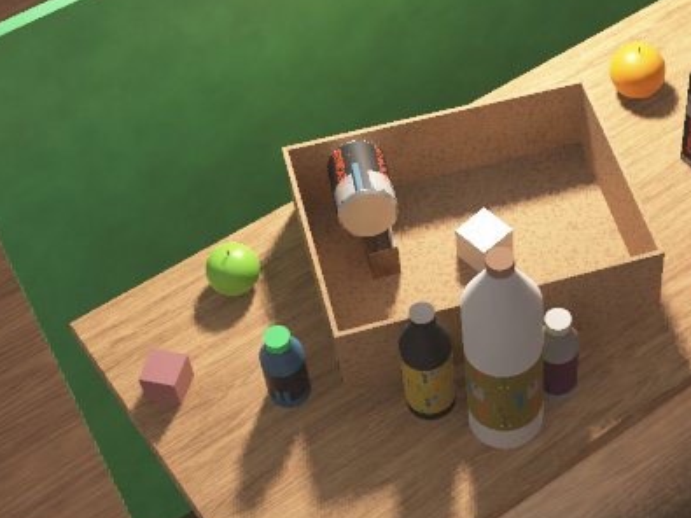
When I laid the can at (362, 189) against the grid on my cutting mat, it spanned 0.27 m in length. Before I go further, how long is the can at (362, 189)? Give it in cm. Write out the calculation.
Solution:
Actual span = 27.0 cm (your figure)
So the length is 27.0 cm.
